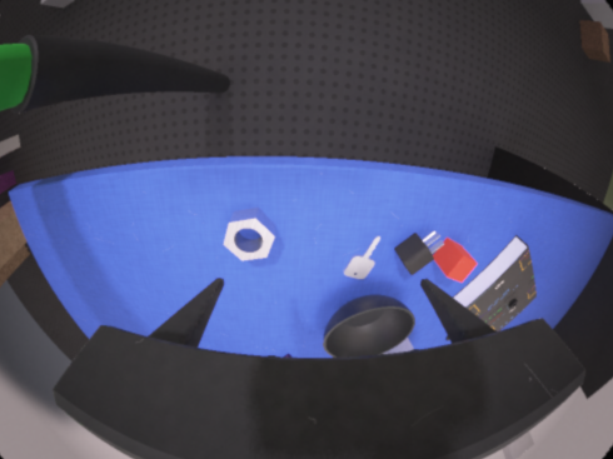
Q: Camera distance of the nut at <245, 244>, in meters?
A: 0.203
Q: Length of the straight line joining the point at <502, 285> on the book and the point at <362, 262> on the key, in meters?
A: 0.234
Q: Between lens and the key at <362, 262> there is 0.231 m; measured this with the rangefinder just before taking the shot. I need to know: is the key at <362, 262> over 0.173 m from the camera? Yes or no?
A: yes
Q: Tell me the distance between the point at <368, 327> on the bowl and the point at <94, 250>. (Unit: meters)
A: 0.366
